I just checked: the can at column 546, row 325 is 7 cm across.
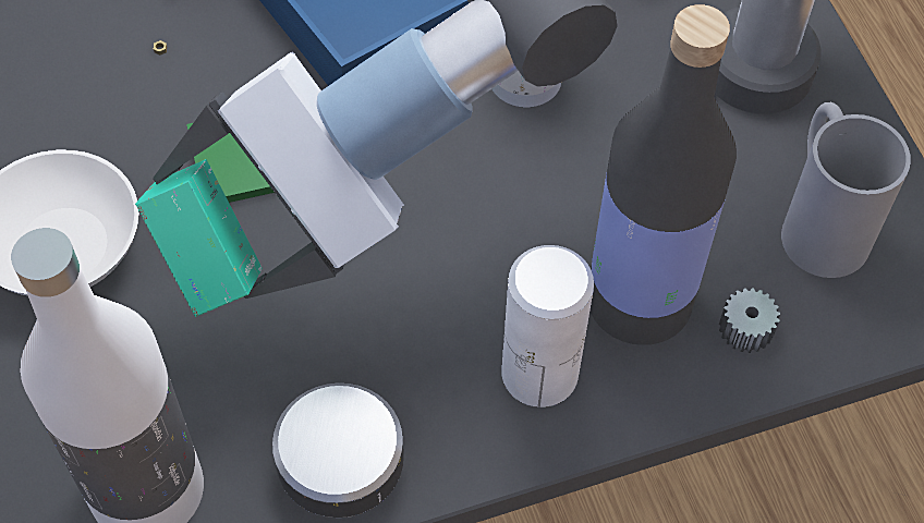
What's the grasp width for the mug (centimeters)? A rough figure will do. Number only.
9
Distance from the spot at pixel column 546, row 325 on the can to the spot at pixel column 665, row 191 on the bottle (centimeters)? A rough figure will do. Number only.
15
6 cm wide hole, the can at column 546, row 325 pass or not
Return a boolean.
False
